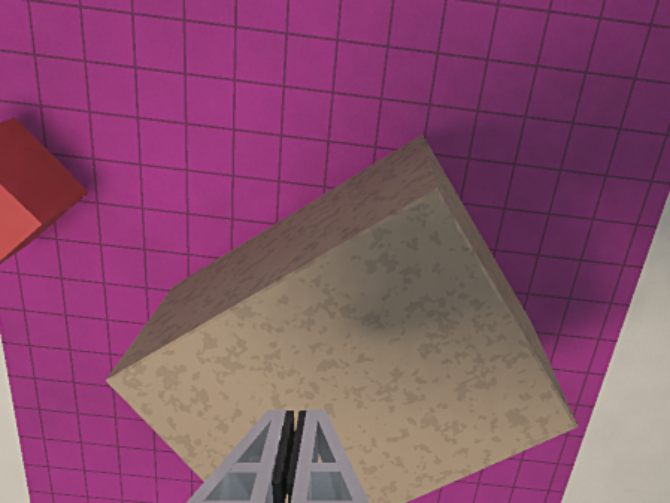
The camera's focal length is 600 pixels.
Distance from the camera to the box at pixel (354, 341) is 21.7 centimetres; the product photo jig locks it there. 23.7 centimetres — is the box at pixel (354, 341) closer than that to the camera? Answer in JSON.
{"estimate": true}

